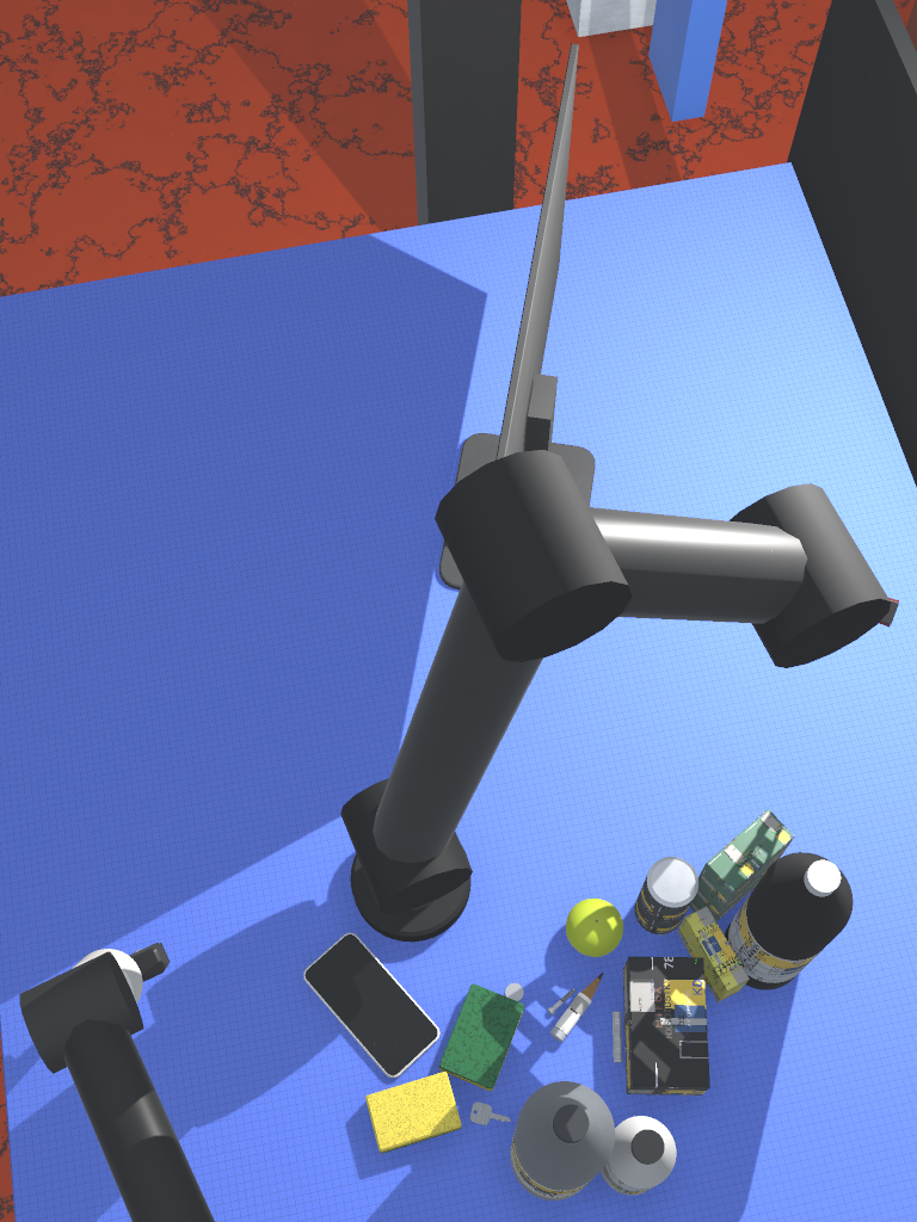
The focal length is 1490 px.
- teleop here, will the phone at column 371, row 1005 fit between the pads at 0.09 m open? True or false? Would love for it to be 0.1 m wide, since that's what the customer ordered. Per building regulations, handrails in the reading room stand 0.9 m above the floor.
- True.
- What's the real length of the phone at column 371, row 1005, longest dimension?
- It comes to about 0.15 m.
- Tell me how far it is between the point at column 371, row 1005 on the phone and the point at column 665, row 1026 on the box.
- Around 0.31 m, point to point.
